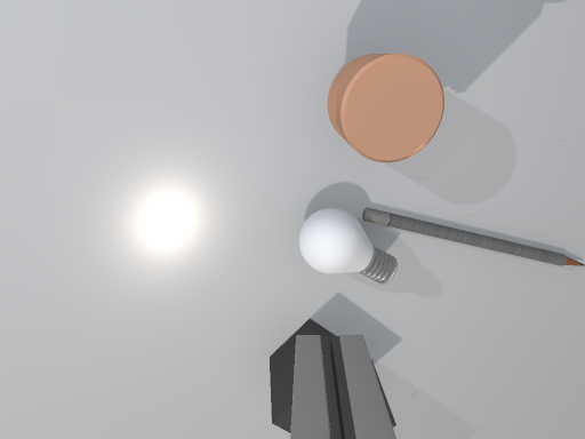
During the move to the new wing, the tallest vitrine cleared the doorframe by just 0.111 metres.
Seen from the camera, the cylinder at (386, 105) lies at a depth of 0.153 metres.
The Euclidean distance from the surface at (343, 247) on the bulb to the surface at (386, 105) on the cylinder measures 0.067 metres.
